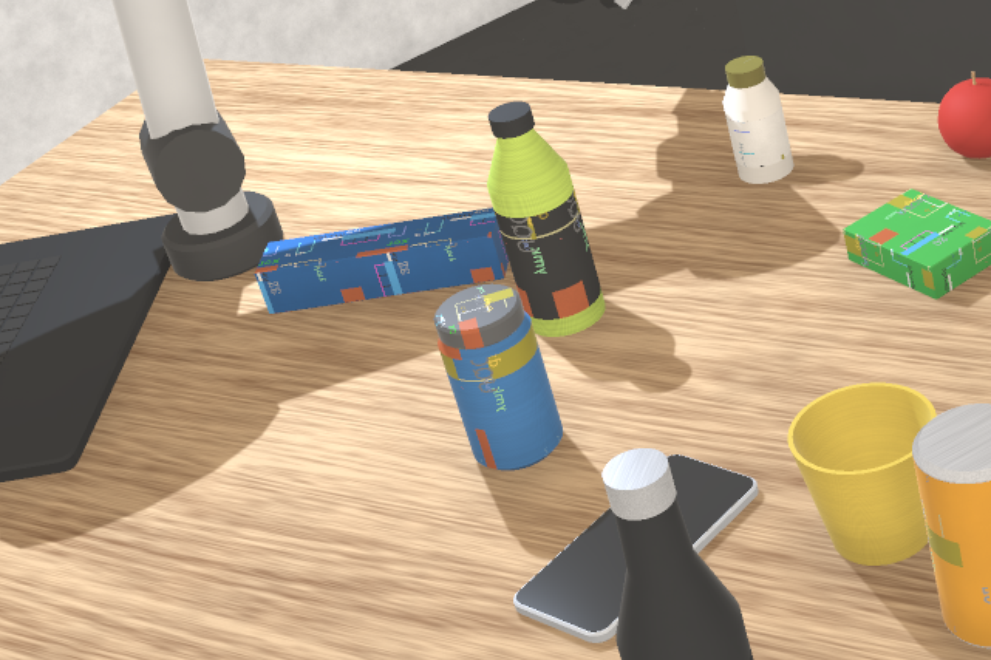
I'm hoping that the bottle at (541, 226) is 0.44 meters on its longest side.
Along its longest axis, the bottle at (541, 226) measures 0.18 meters.
